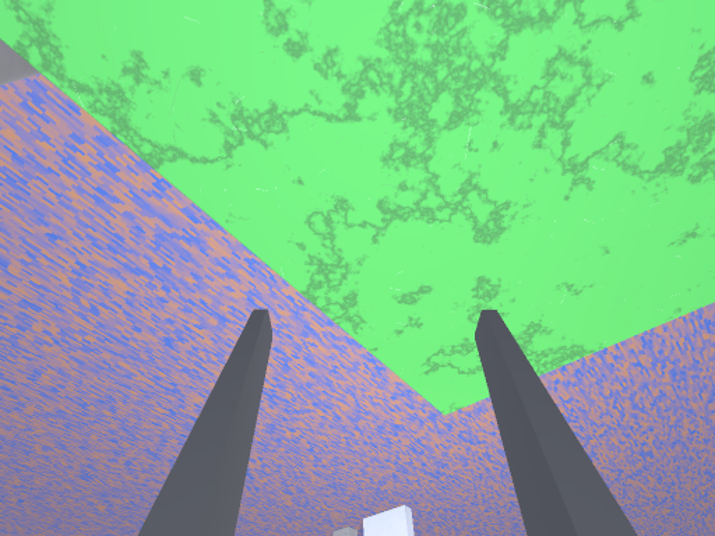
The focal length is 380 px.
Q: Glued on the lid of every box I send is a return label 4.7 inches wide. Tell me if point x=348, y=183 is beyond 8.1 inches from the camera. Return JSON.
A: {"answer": true}
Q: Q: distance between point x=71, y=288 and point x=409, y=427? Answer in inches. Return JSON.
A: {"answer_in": 53.8}
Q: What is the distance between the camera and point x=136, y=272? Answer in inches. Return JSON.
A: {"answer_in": 45.2}
